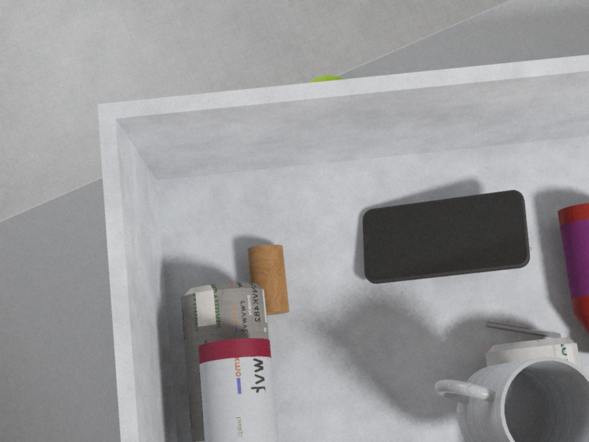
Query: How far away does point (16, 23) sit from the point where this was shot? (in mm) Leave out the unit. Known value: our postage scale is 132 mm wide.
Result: 1779
